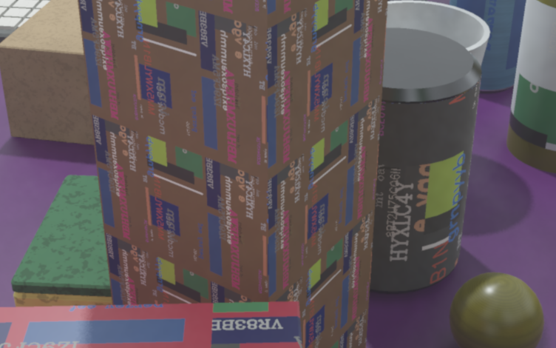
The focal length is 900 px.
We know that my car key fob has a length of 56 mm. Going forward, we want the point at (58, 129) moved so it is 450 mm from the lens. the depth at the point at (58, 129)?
~552 mm
